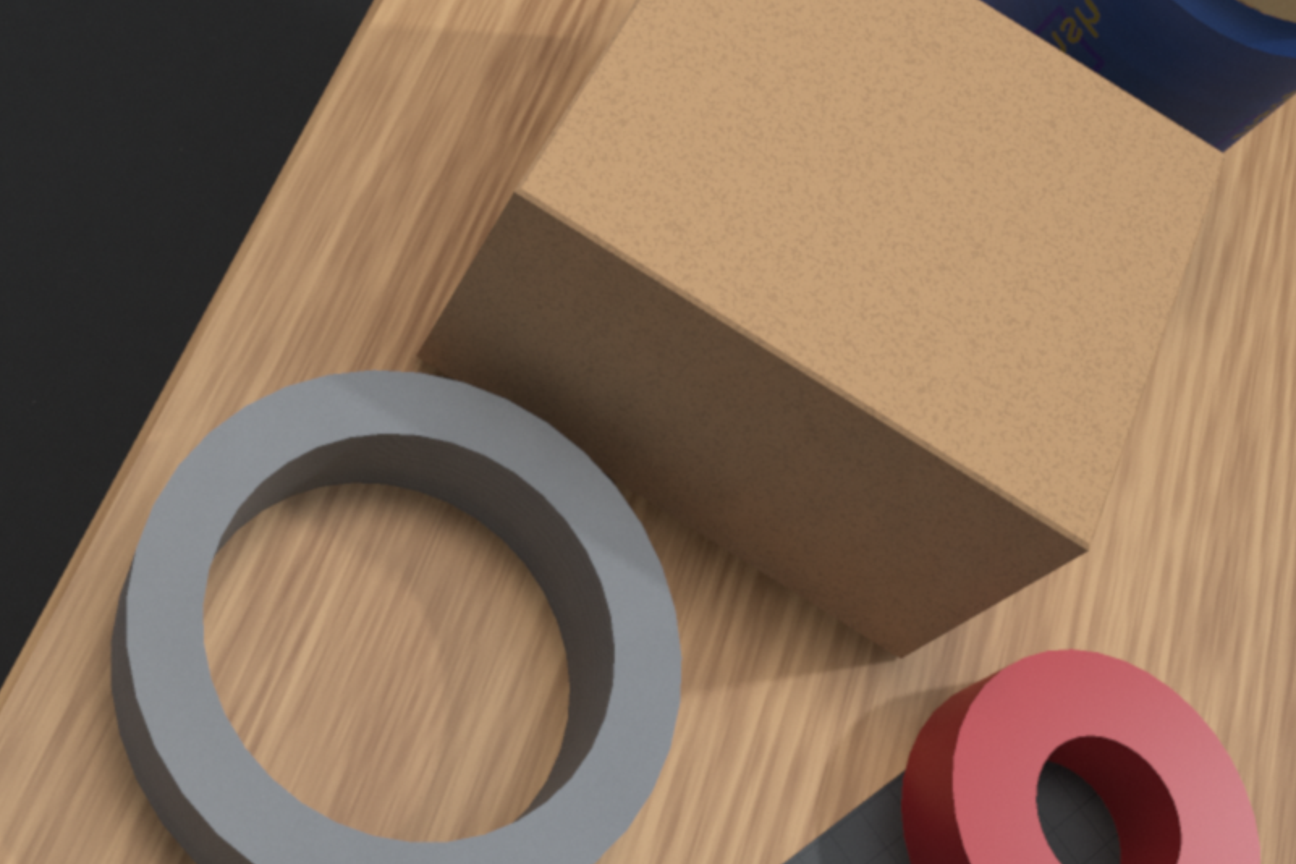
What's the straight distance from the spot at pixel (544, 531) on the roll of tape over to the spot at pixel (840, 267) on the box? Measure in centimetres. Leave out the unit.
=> 7.4
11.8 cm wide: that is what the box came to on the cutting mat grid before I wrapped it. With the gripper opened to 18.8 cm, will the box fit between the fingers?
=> Yep
